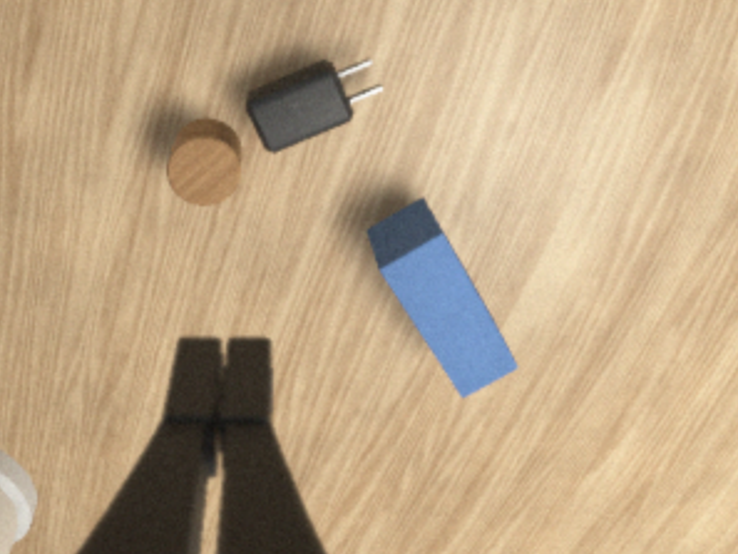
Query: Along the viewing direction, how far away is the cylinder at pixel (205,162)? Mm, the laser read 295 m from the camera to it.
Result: I think there's been a mix-up: it looks like 295 mm, not 295 m.
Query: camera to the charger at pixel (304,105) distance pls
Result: Somewhere near 295 mm.
